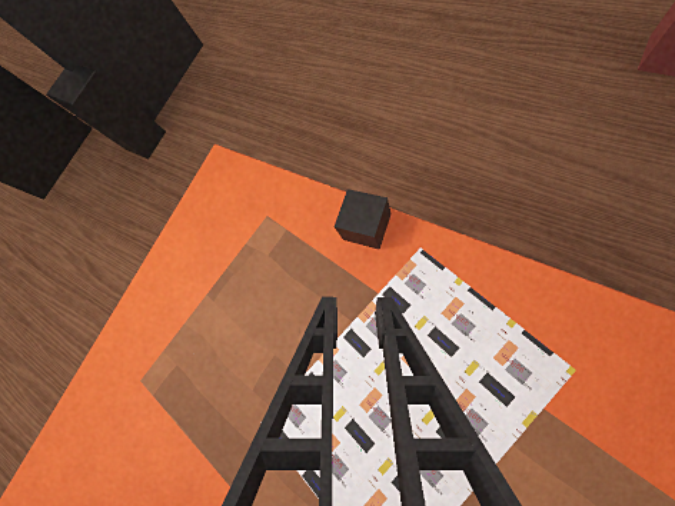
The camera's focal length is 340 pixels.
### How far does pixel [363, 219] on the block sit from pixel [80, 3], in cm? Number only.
153.6

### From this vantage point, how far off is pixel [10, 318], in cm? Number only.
152.5

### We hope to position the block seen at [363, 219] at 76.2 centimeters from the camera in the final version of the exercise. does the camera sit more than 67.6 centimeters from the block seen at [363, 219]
no

